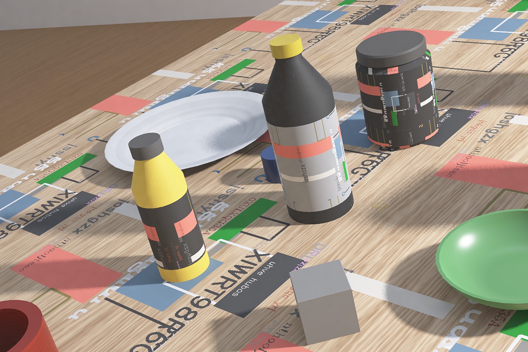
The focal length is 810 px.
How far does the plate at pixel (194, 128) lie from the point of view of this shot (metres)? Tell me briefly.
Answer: 1.089 meters, roughly.
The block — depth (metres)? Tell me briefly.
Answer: I'd estimate 0.641 meters.
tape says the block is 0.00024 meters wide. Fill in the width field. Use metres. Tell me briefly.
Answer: 0.00024 meters can't be right. It looks like about 0.045 meters.
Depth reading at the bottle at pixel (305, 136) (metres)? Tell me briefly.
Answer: Approximately 0.771 meters.
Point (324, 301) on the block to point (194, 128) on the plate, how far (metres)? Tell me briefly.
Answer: Around 0.498 meters.
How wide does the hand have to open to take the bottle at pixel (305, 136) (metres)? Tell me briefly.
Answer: I'd estimate 0.068 meters.
